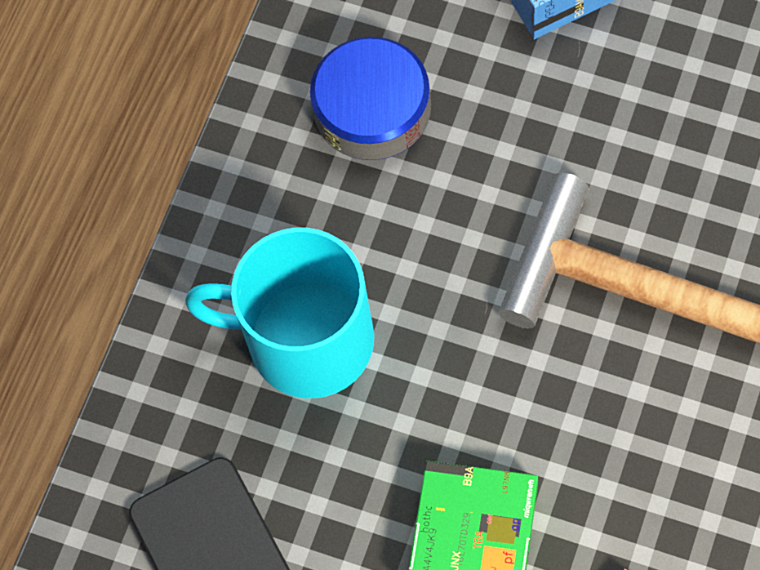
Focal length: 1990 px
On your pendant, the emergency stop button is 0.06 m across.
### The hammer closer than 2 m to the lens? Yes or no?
Yes

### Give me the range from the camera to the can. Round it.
1.4 m

